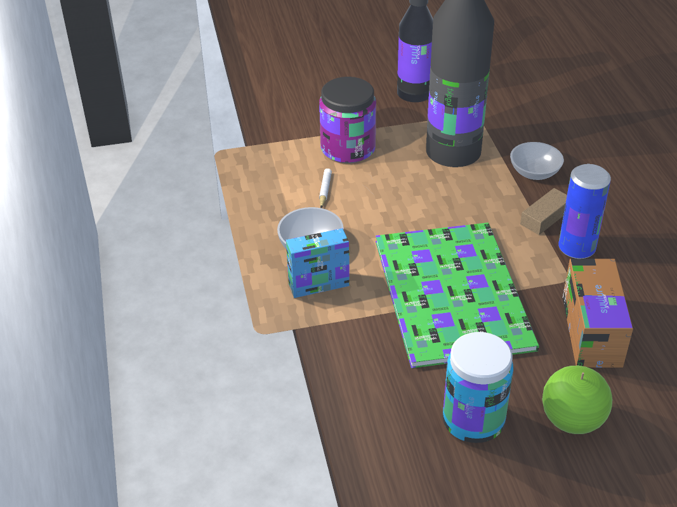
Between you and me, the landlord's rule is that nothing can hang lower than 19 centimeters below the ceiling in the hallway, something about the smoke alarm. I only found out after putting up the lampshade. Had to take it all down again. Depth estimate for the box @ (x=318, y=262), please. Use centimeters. 137 centimeters
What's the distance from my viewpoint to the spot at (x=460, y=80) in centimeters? 150.1 centimeters
